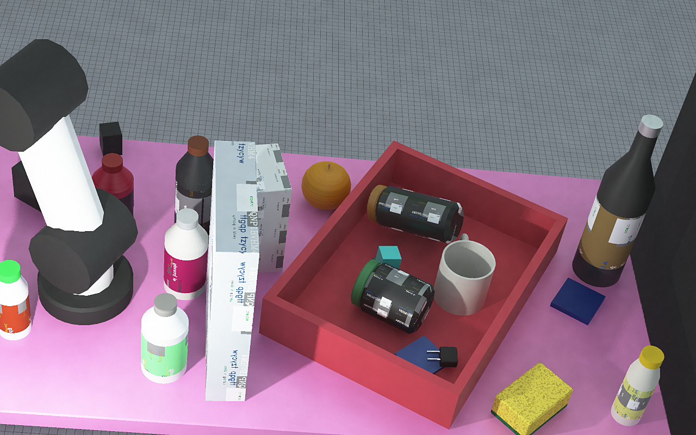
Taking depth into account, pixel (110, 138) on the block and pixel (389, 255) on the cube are 0.49 metres apart.
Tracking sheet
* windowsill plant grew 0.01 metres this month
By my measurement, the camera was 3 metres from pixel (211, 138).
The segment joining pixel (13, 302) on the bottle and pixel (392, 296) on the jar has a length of 0.51 metres.
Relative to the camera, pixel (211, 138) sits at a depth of 3 metres.
